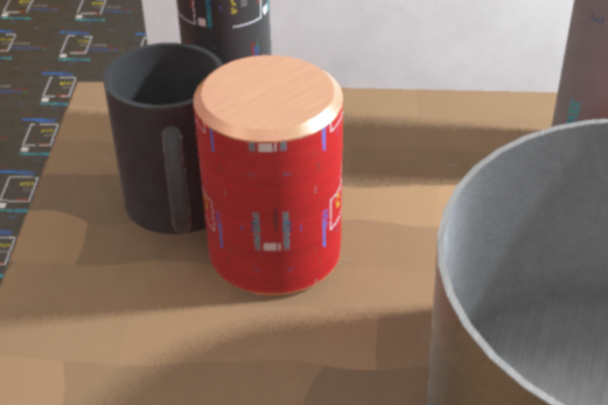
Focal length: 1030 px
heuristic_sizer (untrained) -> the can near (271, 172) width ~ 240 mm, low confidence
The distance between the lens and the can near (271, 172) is 501 mm.
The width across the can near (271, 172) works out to 71 mm.
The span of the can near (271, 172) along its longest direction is 125 mm.
